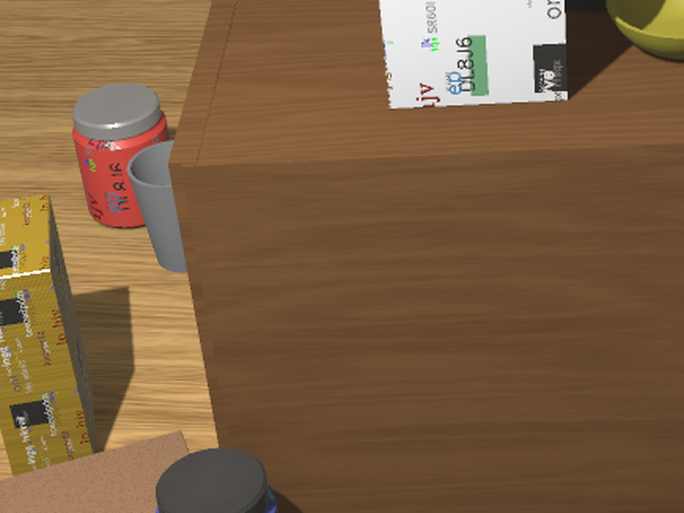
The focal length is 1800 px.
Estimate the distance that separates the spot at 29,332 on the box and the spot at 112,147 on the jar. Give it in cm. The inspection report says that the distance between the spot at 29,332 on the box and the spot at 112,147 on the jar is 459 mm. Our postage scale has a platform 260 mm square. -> 45.9cm.
